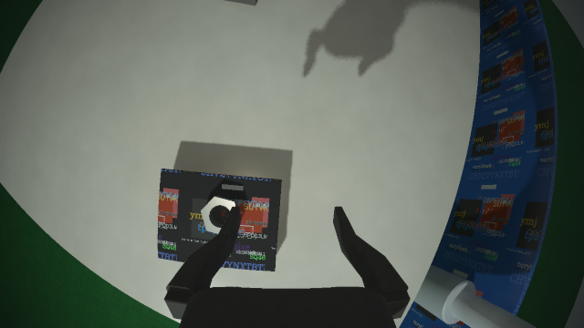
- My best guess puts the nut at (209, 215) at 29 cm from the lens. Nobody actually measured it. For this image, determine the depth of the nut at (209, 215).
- 25 cm.
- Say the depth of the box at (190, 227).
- 27 cm.
